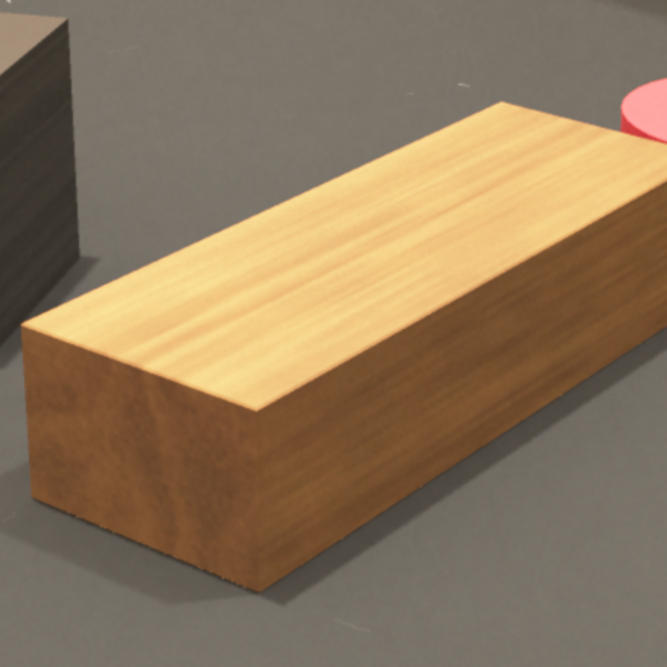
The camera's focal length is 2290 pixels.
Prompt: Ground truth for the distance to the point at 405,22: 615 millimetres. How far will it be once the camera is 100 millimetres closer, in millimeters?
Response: Going by the figure you gave, it's 515 millimetres.

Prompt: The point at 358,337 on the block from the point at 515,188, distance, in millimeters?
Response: I get 71 millimetres.

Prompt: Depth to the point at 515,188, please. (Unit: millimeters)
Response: The depth is 419 millimetres.

